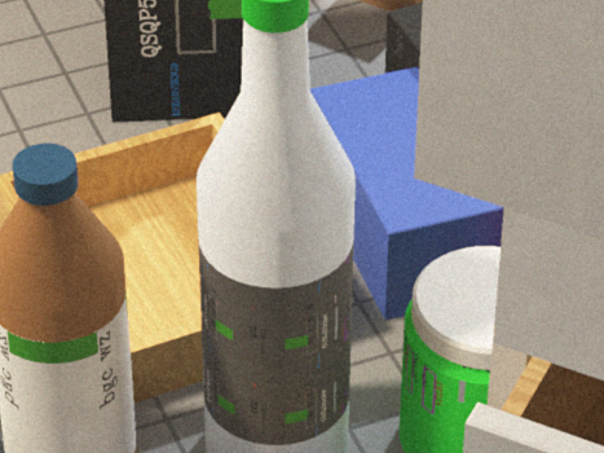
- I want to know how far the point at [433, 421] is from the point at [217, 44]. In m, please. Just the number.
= 0.327
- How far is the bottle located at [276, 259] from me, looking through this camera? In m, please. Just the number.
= 1.072
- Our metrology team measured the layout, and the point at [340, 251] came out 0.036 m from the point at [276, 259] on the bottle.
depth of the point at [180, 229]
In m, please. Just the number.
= 1.322
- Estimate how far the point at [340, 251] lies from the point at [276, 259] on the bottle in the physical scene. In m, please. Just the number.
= 0.036
